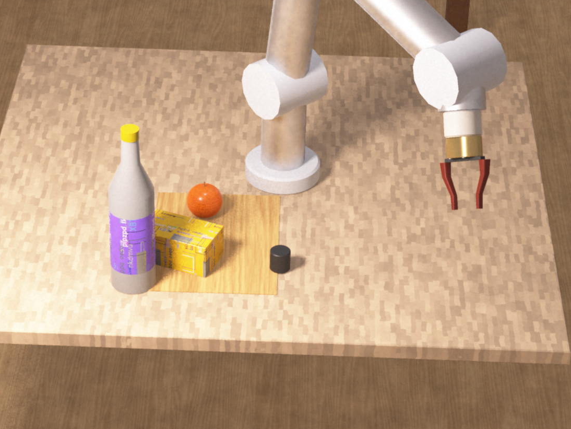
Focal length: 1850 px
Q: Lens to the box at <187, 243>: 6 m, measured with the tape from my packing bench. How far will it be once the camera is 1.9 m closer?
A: 4.1 m
